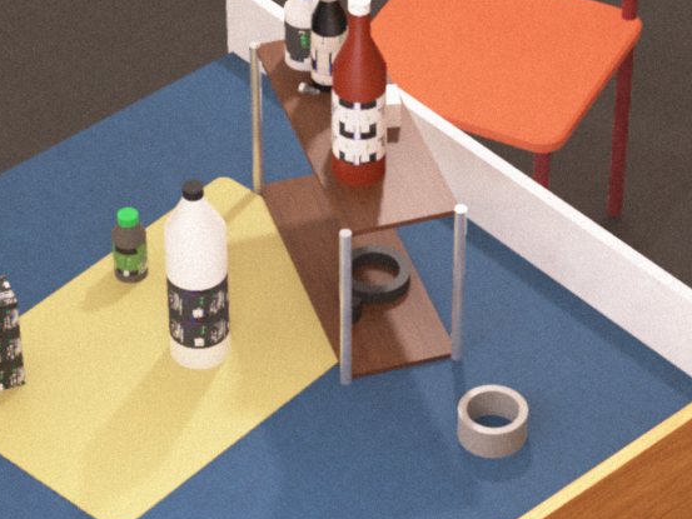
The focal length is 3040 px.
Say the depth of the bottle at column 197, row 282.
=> approx. 432 cm
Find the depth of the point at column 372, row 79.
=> approx. 418 cm
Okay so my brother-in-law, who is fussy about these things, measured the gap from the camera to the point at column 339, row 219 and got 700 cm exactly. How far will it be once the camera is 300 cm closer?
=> 400 cm
